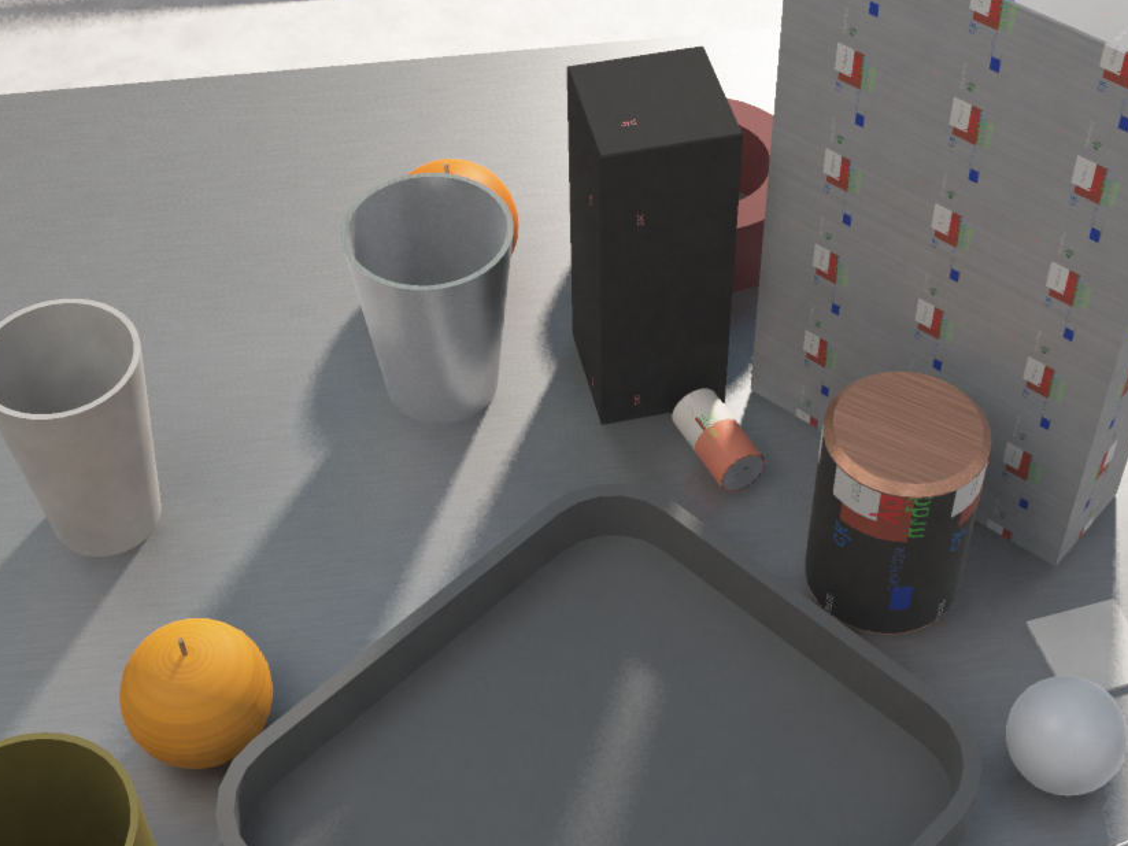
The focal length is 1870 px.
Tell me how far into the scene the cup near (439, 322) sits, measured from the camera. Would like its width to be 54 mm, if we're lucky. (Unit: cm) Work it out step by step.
Physical size ≈ 7.3 cm
Endpoints: (357, 290), (504, 304)
Size in the image = sqrt((504 - 357)^2 + (304 - 290)^2) = 148 px
Distance from the camera = focal length * physical size / size in the image = 1870 * 7.3 / 148 = 92.2 cm
